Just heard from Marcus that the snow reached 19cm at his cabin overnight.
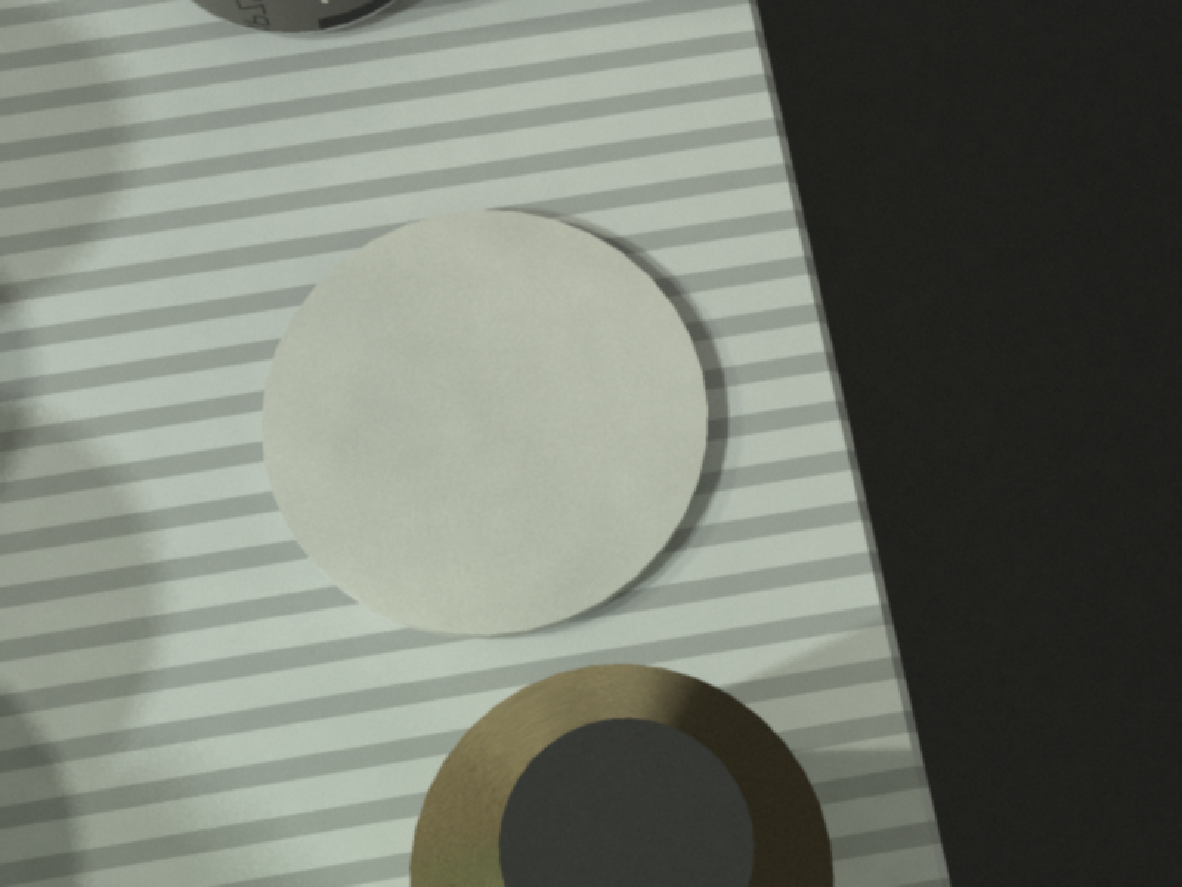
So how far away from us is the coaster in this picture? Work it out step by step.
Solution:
Real span: about 8.6 cm
Opposite edges: (262, 424), (706, 424)
Span in pixels = 706 - 262 = 444 px
Focal length: about 1930 px
Depth = focal length * real span / span in pixels = 1930 * 8.6 / 444 = 37.4 cm
